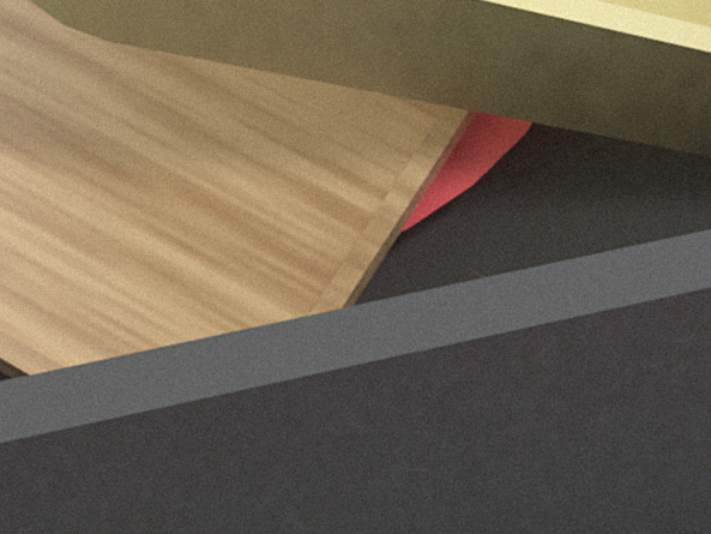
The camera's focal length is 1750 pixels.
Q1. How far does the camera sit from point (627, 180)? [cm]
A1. roughly 50.9 centimetres

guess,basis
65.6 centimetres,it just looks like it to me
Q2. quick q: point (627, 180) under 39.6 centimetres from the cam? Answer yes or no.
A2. no

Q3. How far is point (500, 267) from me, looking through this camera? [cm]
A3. roughly 49.3 centimetres

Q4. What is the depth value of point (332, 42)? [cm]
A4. roughly 38.3 centimetres

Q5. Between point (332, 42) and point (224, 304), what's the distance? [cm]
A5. roughly 9.3 centimetres

